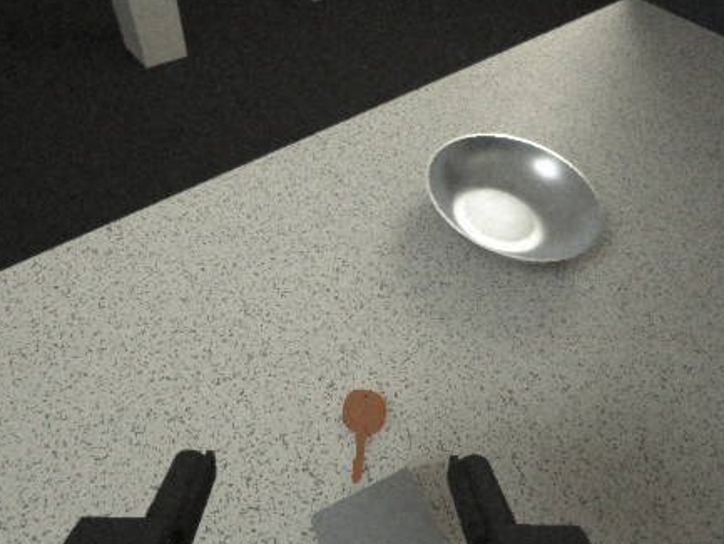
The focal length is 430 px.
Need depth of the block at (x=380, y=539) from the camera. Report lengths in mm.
202 mm
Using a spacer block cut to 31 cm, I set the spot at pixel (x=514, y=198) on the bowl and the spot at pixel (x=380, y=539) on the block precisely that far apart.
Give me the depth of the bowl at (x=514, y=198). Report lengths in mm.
405 mm
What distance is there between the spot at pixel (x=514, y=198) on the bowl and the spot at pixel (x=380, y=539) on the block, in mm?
310 mm
